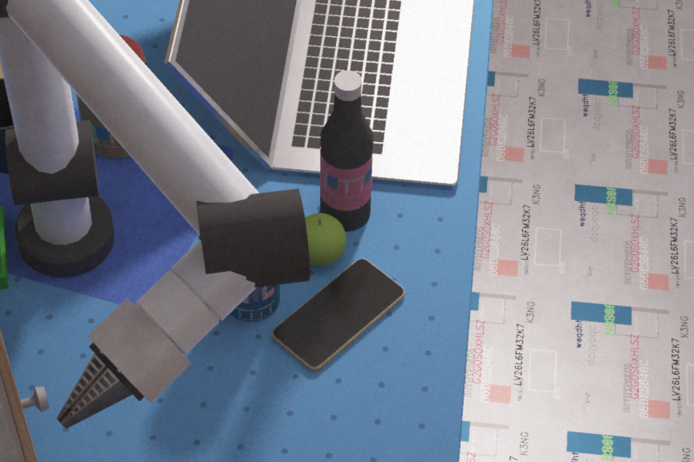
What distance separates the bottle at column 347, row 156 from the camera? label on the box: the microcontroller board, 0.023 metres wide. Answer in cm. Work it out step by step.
Physical span ~ 5.9 cm
Opposite edges: (320, 151), (372, 151)
Apparent span = 372 - 320 = 52 px
Focal length ~ 1780 px
Distance = focal length * physical span / apparent span = 1780 * 5.9 / 52 = 202.0 cm
